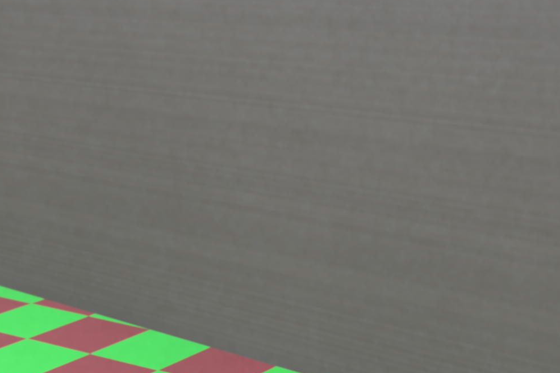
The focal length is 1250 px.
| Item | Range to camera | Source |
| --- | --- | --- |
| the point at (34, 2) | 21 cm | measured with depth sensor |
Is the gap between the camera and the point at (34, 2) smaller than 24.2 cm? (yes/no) Yes.
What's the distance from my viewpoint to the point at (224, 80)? Roughly 18.3 cm.
